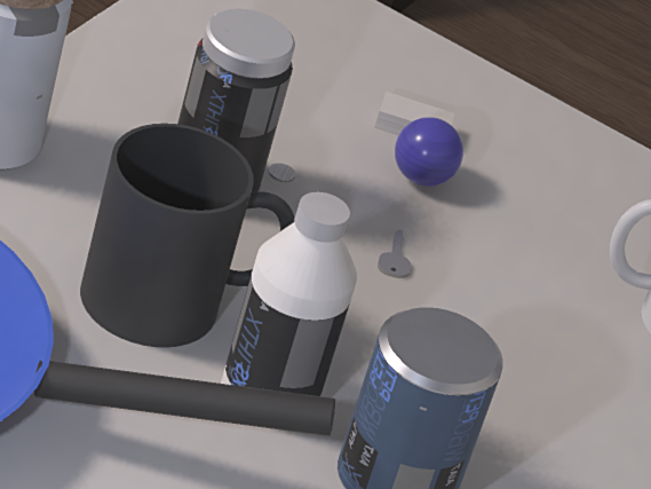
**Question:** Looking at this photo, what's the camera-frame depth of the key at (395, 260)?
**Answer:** Approx. 1.88 metres.

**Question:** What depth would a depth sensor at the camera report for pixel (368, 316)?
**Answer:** Approx. 1.83 metres.

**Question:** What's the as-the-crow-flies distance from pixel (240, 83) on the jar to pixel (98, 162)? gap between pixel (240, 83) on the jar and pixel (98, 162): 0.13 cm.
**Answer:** Roughly 0.13 metres. The 0.13 cm figure must have the wrong number or unit.

